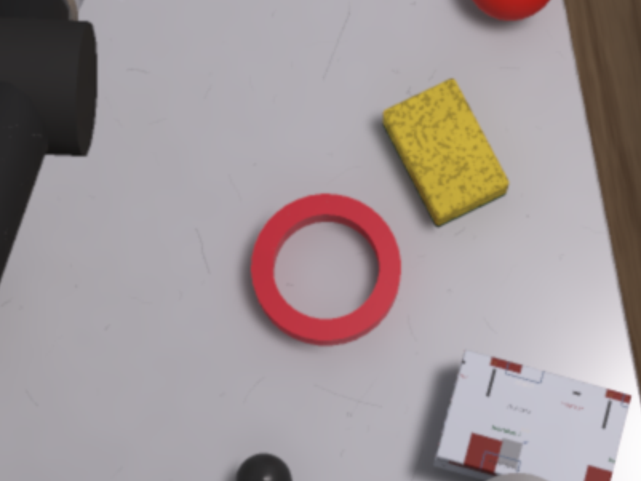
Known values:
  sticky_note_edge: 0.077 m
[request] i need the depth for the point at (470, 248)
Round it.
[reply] About 1.4 m
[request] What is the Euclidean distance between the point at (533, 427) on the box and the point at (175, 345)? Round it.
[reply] About 0.3 m
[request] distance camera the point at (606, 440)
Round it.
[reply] About 1.3 m
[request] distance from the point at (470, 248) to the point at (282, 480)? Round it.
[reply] About 0.2 m
